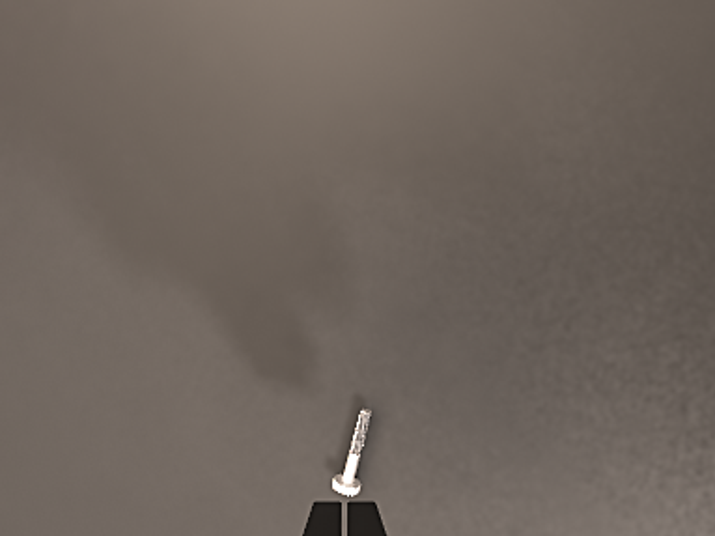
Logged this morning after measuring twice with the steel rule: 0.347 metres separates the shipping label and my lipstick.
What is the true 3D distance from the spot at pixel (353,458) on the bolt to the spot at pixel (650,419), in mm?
That's roughly 70 millimetres.
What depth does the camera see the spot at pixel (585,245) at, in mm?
I'd say 148 millimetres.
